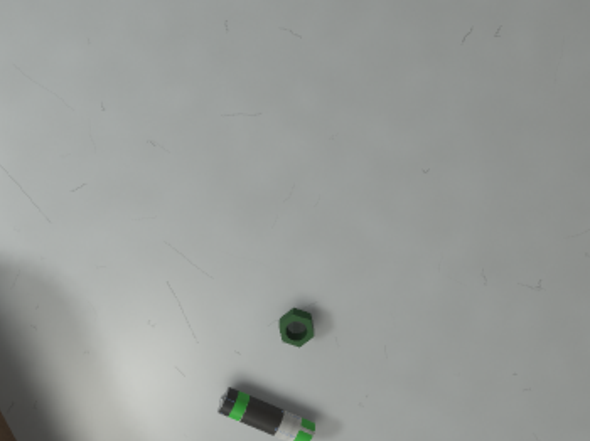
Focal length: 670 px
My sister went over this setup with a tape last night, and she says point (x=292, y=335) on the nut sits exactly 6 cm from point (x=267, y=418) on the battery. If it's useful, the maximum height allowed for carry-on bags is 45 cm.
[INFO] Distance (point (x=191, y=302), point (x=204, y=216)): 6 cm.
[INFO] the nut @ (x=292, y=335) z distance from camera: 43.8 cm.
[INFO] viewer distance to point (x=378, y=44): 38.8 cm.
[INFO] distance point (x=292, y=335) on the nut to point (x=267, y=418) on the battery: 6 cm.
